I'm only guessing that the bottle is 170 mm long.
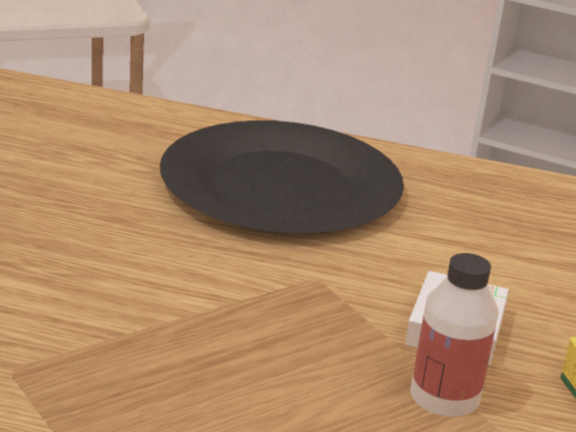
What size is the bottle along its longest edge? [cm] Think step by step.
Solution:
Distance from the camera: about 86.1 cm
Endpoints: (440, 414), (472, 254)
Apparent span = sqrt((472 - 440)^2 + (414 - 254)^2) = 163 px
Focal length: about 1170 px
Actual span = distance from the camera * apparent span / focal length = 86.1 * 163 / 1170 = 12.0 cm
